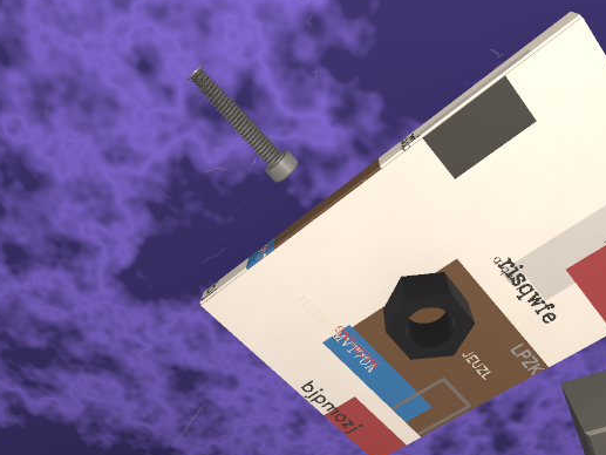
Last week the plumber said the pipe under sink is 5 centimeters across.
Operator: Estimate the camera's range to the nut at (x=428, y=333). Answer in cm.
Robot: 24.6
